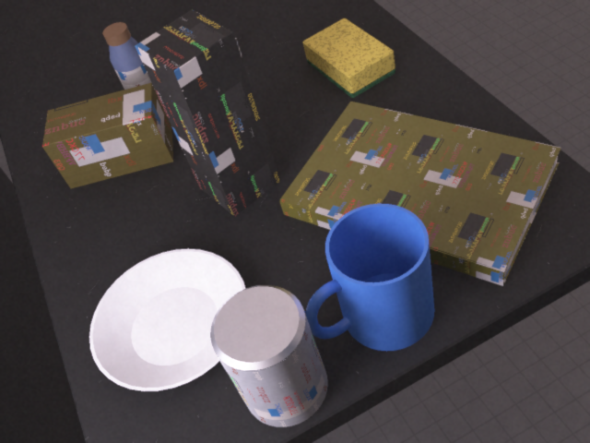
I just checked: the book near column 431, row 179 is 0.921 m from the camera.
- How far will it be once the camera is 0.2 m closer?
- It works out to 0.721 m.
